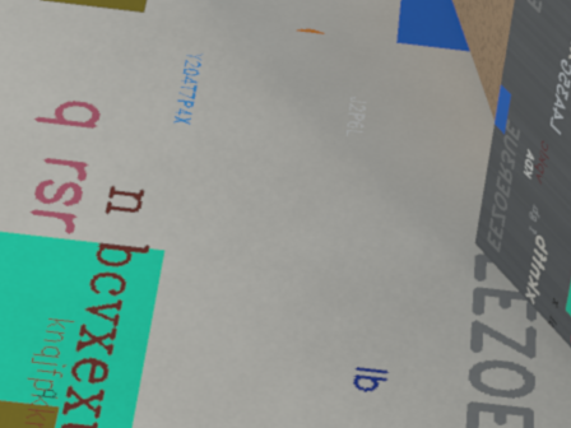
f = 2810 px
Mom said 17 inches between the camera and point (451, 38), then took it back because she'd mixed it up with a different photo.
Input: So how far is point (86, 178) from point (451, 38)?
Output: 3.5 inches
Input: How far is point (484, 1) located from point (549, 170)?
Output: 2.9 inches
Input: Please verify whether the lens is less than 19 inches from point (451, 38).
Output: nope
